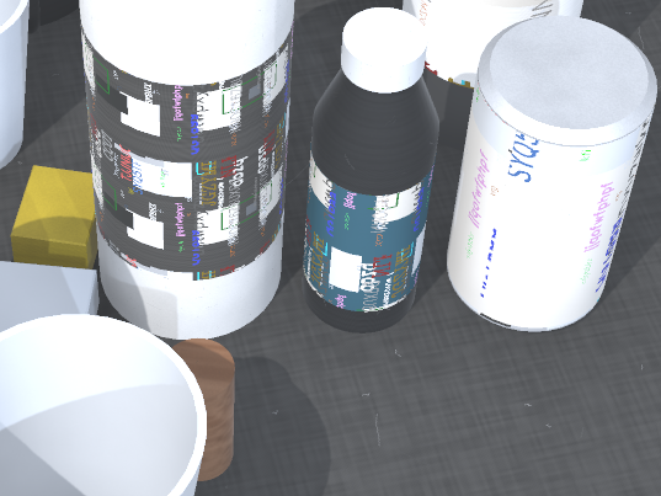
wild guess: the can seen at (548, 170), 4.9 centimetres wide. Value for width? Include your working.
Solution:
Depth ≈ 68.3 cm
Endpoints: (464, 150), (628, 196)
Size in pixels = √((628 - 464)² + (196 - 150)²) = 170 px
Focal length ≈ 1800 px
Actual size = depth · size in pixels / focal length = 68.3 · 170 / 1800 = 6.5 cm
